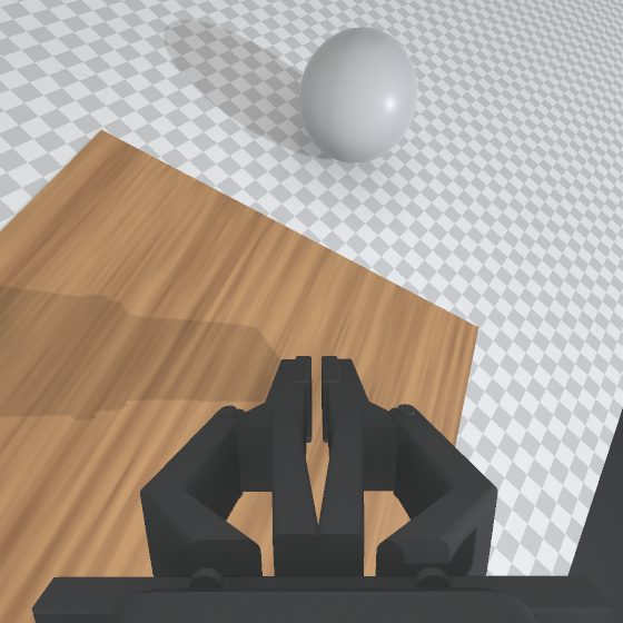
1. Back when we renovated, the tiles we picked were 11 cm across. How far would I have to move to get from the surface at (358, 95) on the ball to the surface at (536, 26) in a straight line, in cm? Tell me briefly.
About 29.9 cm, straight-line.
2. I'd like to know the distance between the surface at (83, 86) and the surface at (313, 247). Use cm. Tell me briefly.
Close to 13.3 cm.
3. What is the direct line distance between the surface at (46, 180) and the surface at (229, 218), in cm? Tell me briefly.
Just about 7.6 cm.
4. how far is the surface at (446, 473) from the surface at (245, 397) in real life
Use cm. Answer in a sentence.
It comes to 8.9 cm.
